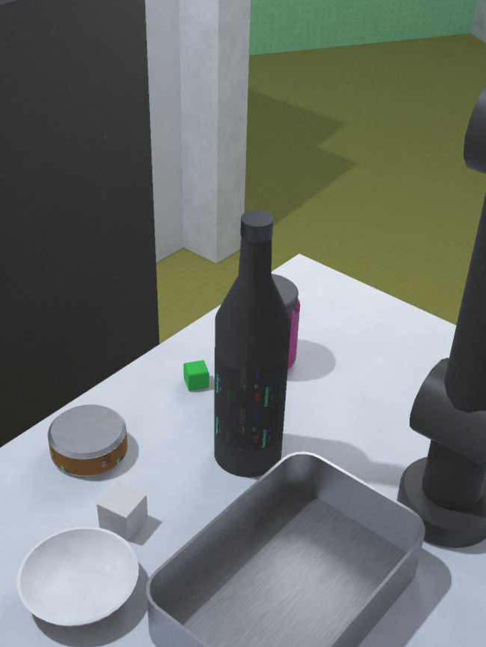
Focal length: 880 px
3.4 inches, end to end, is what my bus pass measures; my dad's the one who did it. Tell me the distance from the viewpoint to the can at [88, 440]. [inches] I'd estimate 37.2 inches.
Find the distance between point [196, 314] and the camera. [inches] Roughly 100.2 inches from the viewpoint.
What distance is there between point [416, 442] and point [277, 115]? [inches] approx 112.8 inches
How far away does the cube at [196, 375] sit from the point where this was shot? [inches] I'd estimate 41.4 inches.
